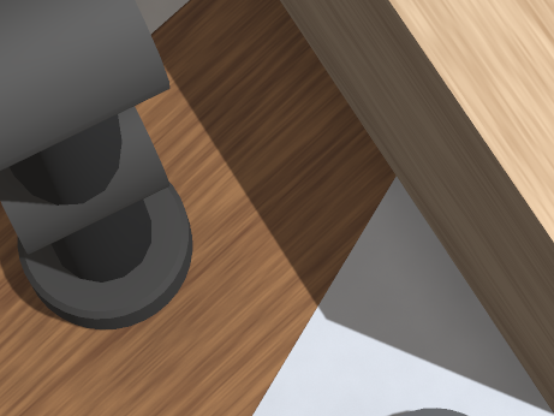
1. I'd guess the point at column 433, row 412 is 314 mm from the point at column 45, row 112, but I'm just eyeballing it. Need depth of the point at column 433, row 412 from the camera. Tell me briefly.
1557 mm or so.
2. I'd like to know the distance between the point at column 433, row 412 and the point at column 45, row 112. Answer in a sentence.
It comes to 598 mm.
